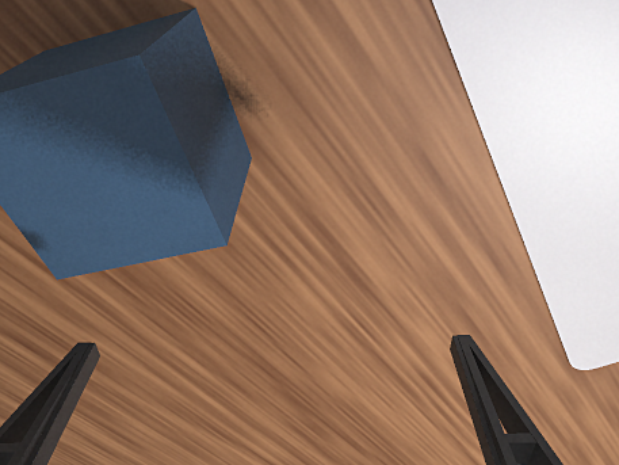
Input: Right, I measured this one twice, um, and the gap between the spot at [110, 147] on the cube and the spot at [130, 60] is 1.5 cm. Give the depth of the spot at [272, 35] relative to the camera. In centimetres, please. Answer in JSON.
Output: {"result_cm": 9.7}
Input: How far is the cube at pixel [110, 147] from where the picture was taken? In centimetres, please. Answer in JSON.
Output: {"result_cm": 7.4}
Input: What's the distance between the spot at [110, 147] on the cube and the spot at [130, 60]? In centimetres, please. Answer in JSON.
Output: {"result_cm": 1.5}
